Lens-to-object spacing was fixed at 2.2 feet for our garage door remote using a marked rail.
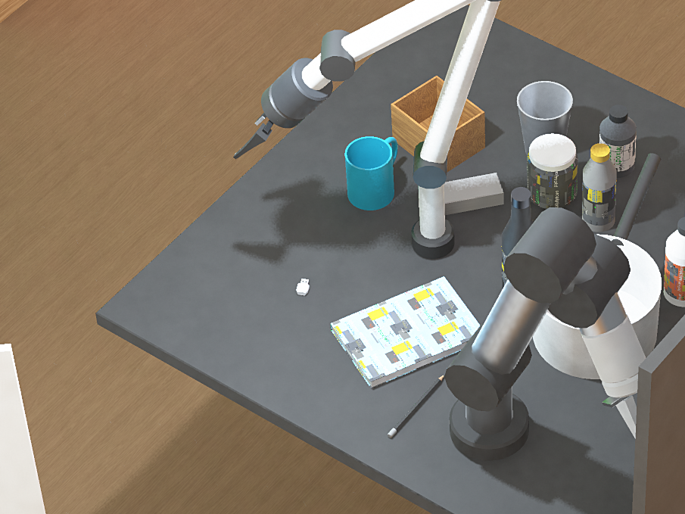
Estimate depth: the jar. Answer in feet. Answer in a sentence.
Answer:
The jar sits 14.9 feet from the camera.
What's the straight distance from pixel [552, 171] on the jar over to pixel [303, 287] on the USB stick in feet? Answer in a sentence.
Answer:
The Euclidean distance from pixel [552, 171] on the jar to pixel [303, 287] on the USB stick measures 1.4 feet.
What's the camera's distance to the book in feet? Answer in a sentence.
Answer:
The depth of the book is 14.5 feet.
